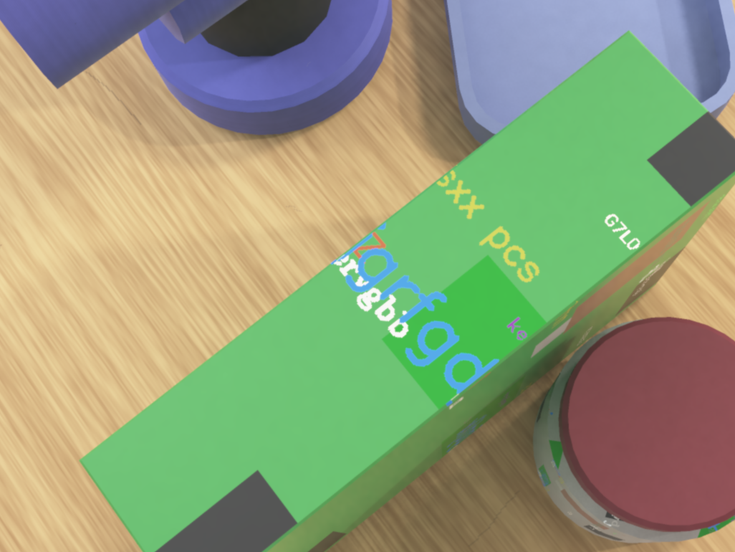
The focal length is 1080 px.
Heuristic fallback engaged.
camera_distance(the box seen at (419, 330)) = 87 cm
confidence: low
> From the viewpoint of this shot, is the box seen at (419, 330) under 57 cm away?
Yes
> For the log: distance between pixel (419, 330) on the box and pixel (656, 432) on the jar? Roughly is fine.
11 cm
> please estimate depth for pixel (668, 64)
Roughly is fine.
51 cm
